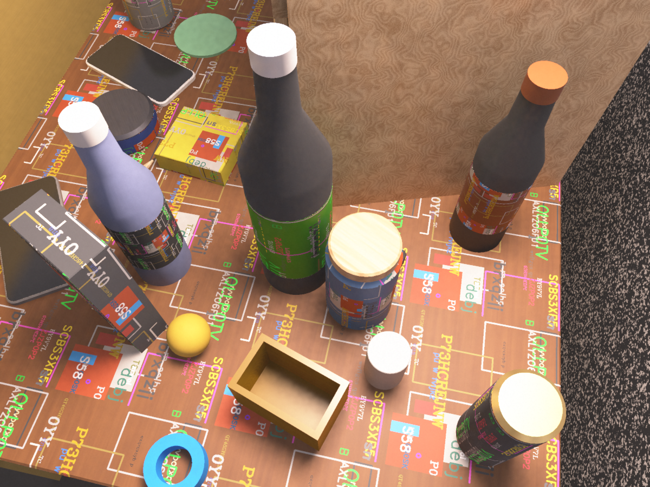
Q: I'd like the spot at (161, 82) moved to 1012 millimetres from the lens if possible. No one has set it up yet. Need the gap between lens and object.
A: approximately 716 millimetres
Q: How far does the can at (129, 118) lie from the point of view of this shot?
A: approximately 650 millimetres
